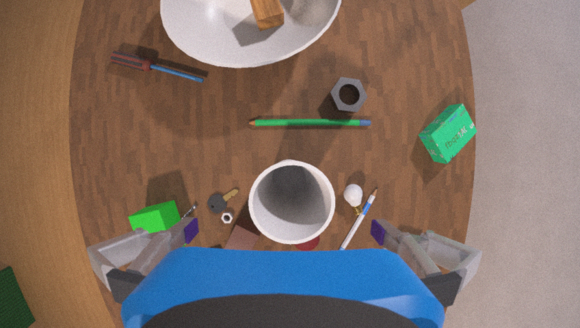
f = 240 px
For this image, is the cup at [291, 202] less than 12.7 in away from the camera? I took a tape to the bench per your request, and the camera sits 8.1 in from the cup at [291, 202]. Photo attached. Yes
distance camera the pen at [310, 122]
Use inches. Approx. 8.5 in
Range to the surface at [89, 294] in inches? Approx. 33.6 in
